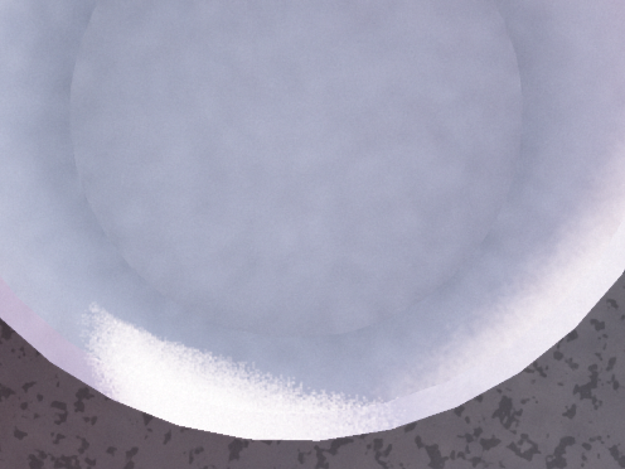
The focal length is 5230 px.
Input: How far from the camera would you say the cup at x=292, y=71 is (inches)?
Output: 26.1
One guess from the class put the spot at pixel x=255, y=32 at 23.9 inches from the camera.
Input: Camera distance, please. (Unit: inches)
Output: 26.2
